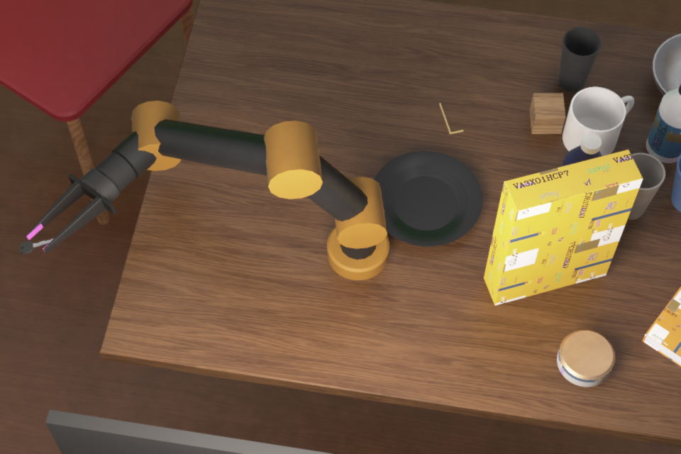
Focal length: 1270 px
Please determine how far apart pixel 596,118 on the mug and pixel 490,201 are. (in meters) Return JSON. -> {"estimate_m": 0.25}
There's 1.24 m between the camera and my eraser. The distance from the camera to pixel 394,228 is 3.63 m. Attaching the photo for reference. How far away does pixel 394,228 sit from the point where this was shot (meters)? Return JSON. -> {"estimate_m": 3.63}
